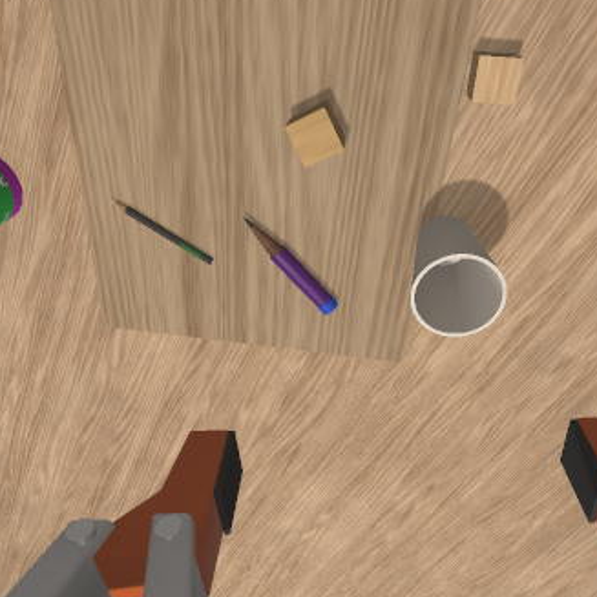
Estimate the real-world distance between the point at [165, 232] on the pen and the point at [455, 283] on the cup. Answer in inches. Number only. 10
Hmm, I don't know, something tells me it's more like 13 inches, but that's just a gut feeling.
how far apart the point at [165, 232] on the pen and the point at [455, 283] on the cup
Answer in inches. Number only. 10
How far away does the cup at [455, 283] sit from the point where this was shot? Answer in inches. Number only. 18
